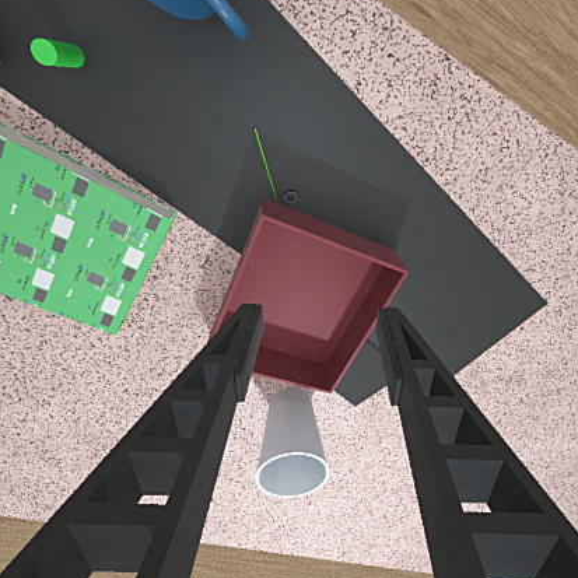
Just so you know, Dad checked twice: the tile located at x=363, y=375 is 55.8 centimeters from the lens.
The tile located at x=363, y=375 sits 55.8 centimeters from the camera.
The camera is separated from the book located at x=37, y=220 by 38.7 centimeters.
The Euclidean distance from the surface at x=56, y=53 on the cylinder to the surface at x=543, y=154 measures 51.2 centimeters.
